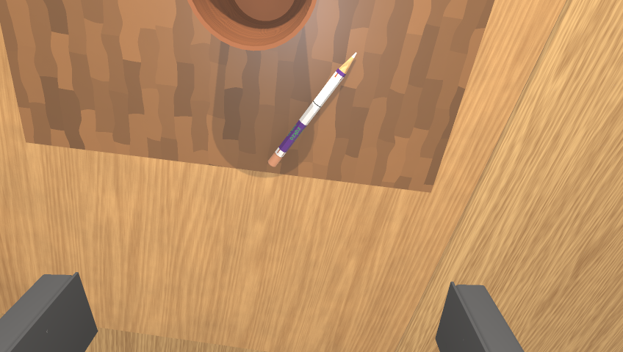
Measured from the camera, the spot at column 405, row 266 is 45.2 cm away.
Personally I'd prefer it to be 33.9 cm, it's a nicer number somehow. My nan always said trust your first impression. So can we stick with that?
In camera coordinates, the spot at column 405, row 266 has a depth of 45.2 cm.
